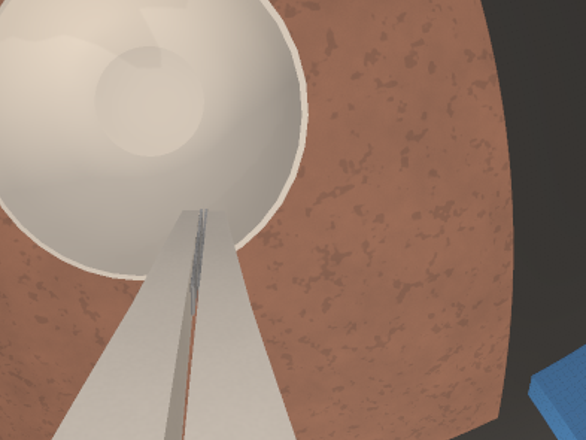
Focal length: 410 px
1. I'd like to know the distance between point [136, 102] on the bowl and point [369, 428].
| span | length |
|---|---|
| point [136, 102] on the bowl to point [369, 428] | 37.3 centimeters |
37.3 centimeters
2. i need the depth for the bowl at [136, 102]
22.3 centimeters
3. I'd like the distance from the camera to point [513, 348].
132.6 centimeters
